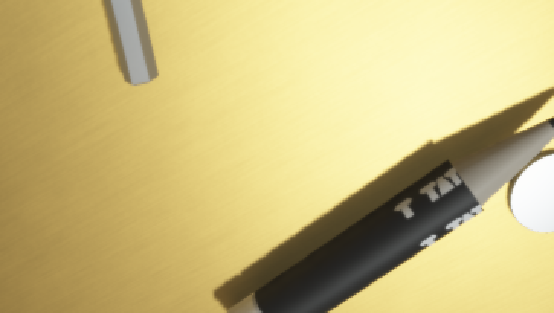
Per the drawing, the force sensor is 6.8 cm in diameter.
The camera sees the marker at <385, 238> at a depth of 19.3 cm.
